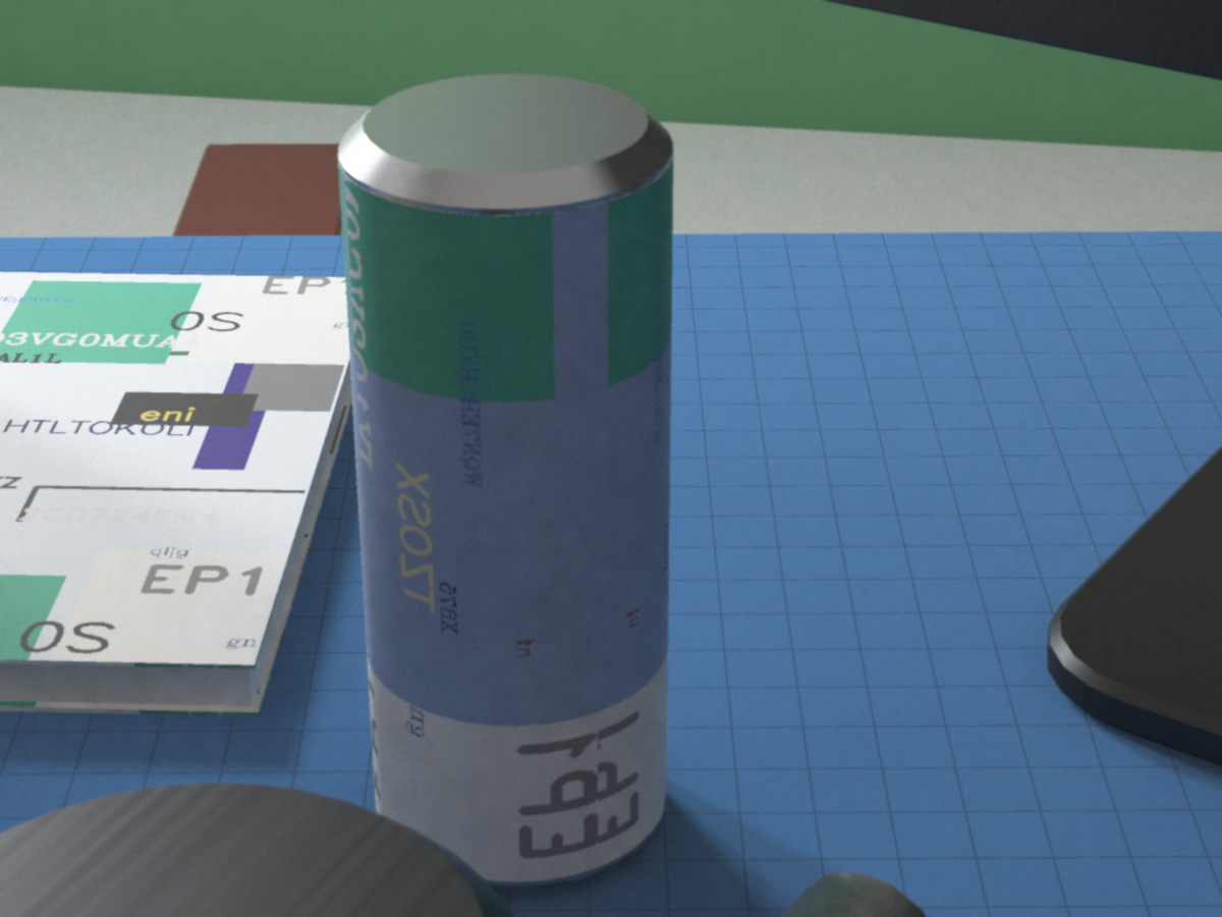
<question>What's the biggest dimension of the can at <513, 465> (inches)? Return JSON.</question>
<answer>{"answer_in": 5.5}</answer>
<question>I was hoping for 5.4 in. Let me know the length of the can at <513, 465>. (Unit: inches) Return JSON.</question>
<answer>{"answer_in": 5.5}</answer>
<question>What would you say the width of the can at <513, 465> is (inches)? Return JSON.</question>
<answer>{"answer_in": 2}</answer>
